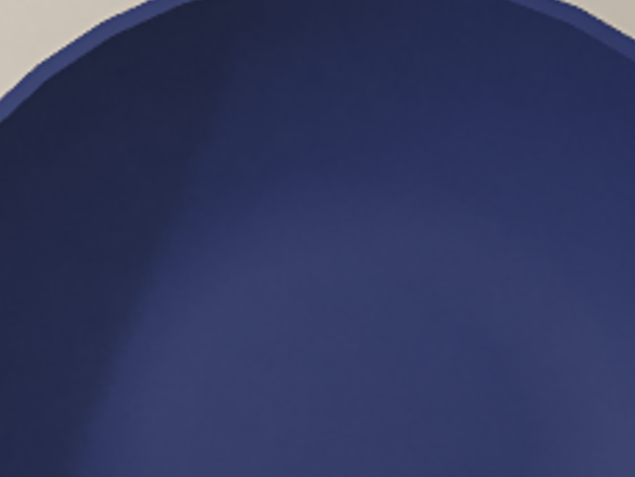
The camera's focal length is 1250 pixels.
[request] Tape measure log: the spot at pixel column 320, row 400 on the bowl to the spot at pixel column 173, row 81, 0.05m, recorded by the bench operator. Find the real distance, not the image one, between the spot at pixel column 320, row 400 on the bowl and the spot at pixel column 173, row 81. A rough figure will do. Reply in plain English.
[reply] Straight line: 0.05m.
